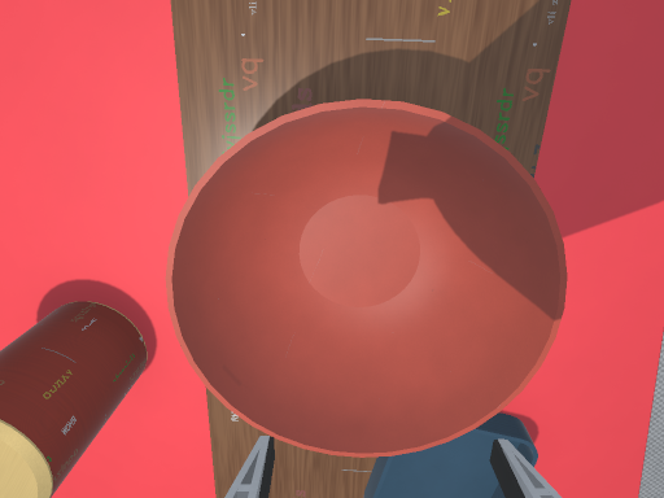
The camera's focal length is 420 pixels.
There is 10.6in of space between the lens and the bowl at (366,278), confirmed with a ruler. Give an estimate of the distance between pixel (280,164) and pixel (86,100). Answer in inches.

approx. 4.9in

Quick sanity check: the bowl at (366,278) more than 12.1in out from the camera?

no

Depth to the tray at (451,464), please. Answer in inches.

approx. 12.8in

